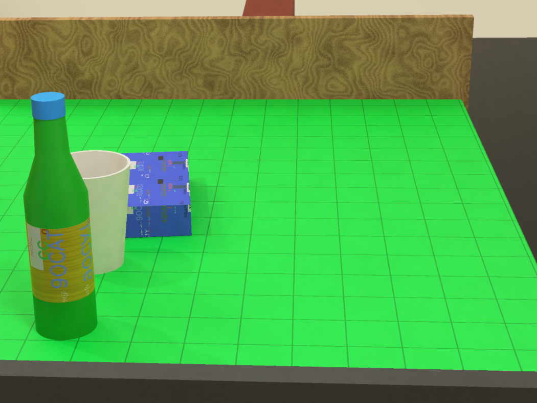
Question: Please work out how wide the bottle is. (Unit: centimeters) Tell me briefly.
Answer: Around 5.9 centimetres across.

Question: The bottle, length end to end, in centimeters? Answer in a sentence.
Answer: That's around 23.6 centimetres.

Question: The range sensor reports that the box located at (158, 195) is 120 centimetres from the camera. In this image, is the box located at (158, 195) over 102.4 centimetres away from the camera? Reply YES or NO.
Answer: YES

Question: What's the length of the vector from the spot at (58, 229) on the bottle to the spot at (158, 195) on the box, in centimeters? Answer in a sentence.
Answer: I get 27.4 centimetres.

